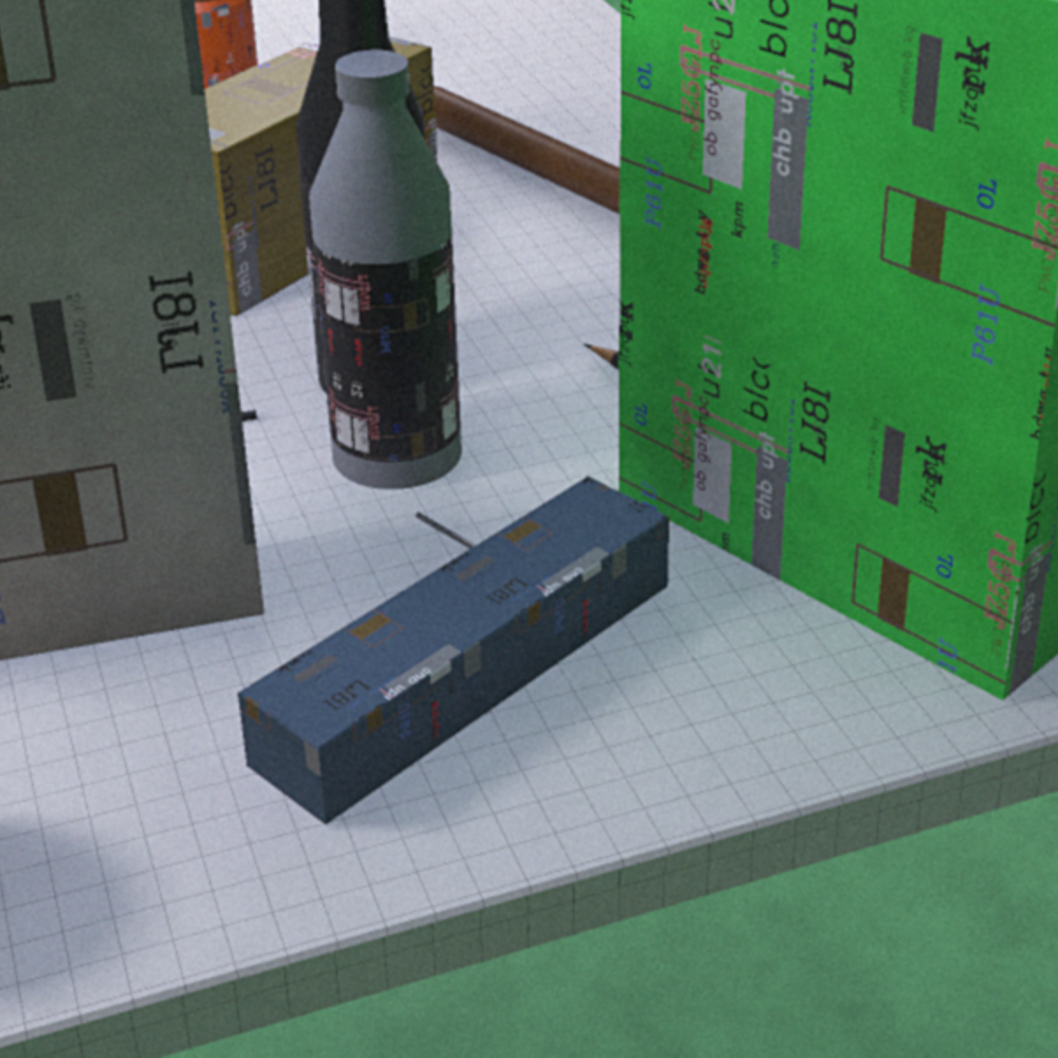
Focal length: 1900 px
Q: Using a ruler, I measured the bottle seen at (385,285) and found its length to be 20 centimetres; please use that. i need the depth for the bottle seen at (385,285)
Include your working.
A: Physical span ~ 20.0 cm, as given
Opposite edges: (368, 51), (403, 487)
Span in the image = sqrt((403 - 368)**2 + (487 - 51)**2) = 437 px
Depth = focal length * physical span / span in the image = 1900 * 20.0 / 437 = 87.0 cm
